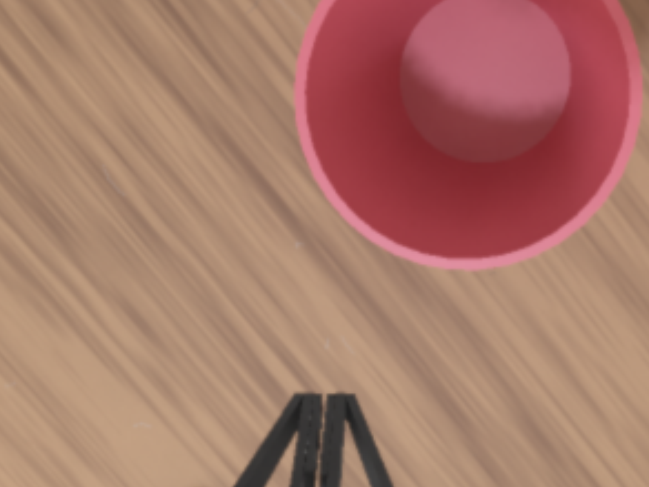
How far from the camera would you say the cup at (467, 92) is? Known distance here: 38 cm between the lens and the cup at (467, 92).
38 cm
